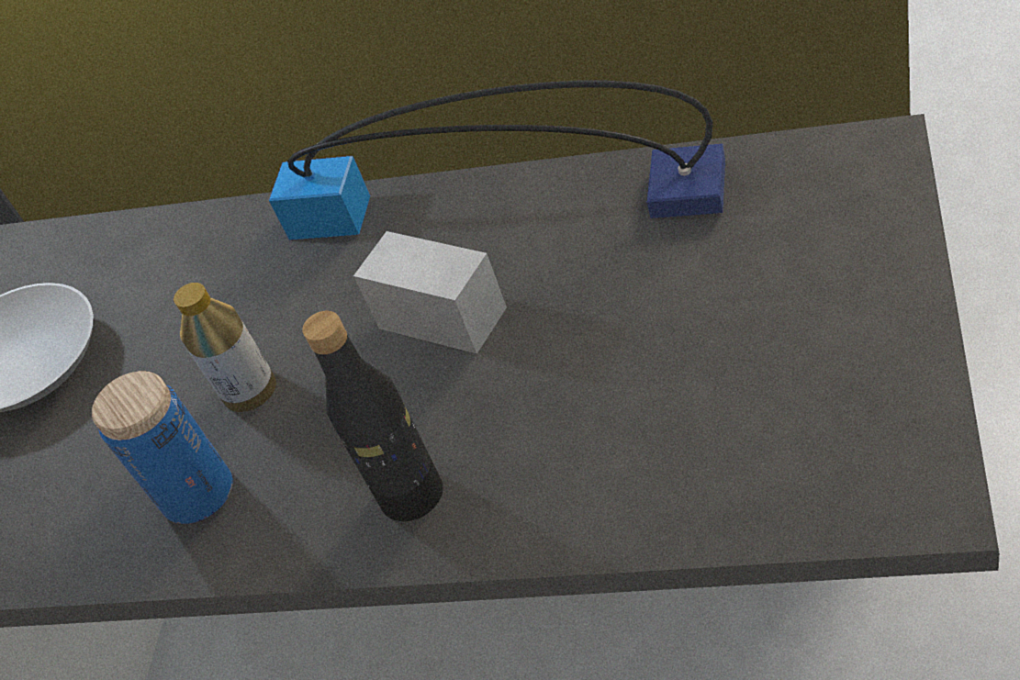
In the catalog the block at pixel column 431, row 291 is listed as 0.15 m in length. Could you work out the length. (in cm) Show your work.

Physical size ~ 15.0 cm (given)
Answer: 15.0 cm
